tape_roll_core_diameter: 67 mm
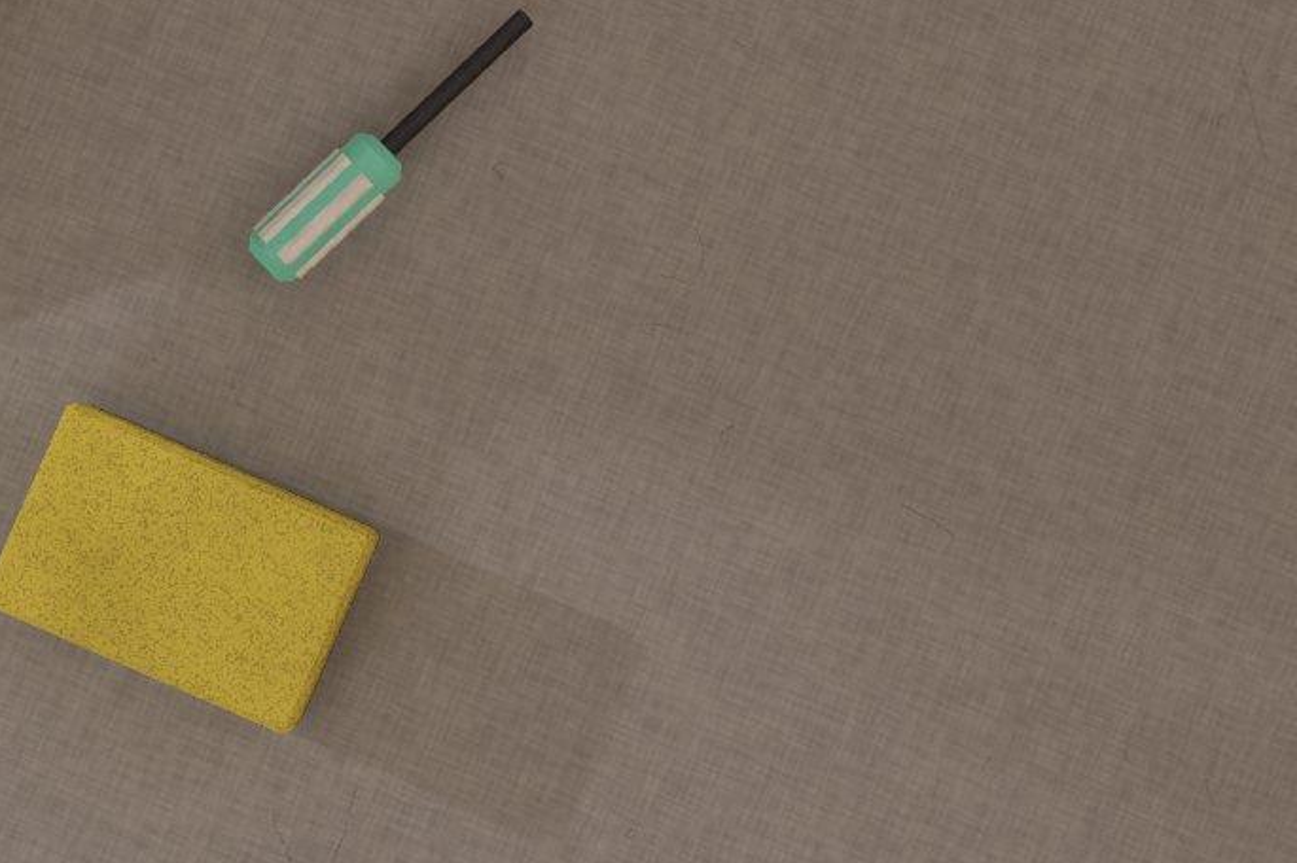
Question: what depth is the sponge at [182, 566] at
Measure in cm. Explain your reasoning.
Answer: Actual span ≈ 6.1 cm
Edges: (137, 668), (226, 464)
Apparent span = √((226 − 137)² + (668 − 464)²) = 223 px
Focal length ≈ 3410 px
Depth = focal length × actual span ÷ apparent span = 3410 × 6.1 ÷ 223 = 93.3 cm
